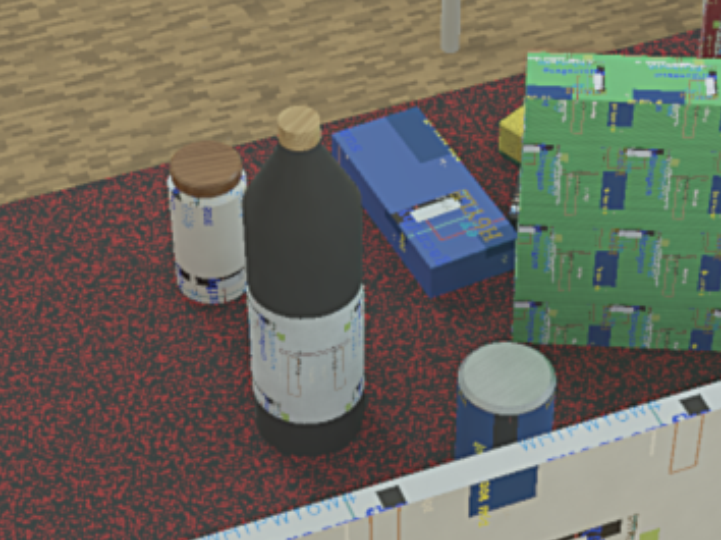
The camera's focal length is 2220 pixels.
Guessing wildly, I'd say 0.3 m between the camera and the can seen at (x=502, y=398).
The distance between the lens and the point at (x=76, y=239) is 1.94 m.
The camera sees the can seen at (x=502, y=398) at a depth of 1.65 m.
